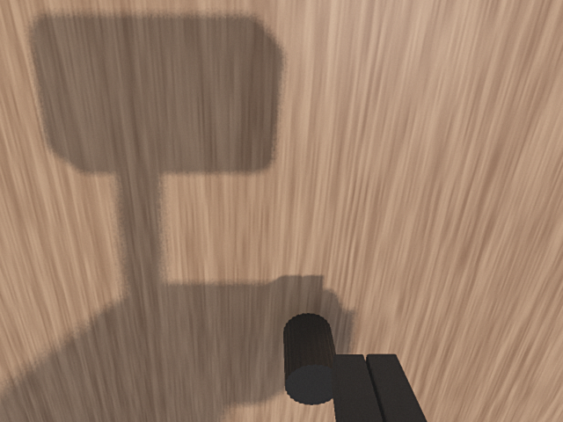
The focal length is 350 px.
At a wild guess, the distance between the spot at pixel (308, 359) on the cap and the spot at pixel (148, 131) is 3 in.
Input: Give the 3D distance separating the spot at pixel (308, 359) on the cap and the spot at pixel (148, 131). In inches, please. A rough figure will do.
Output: ~4 in
